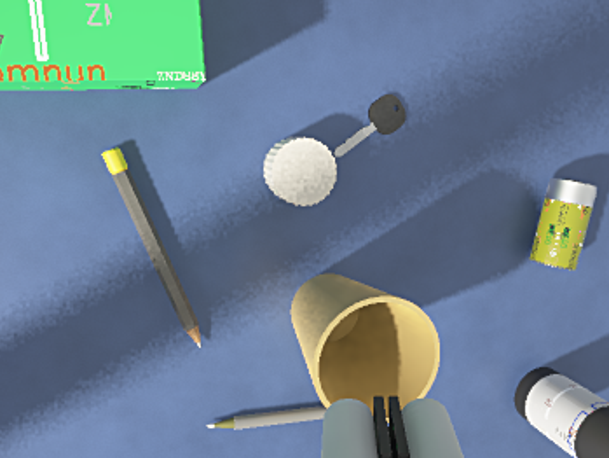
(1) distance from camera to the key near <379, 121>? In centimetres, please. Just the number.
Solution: 38
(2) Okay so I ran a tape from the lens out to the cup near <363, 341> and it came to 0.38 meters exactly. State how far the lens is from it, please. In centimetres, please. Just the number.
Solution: 38
